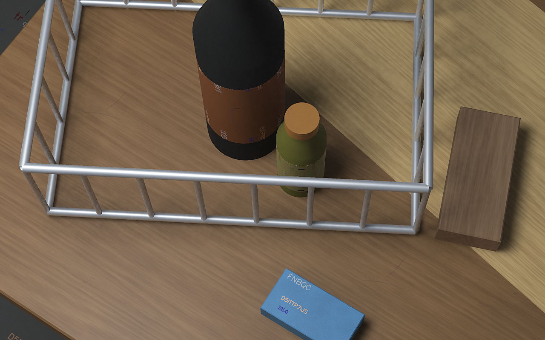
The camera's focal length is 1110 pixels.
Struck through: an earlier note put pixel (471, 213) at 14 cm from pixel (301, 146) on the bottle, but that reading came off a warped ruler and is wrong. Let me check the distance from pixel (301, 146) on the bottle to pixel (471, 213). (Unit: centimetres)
approx 17.7 cm
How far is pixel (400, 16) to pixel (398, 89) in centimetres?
Just about 7.9 cm.
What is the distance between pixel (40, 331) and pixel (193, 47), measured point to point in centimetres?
My estimate is 96.3 cm.
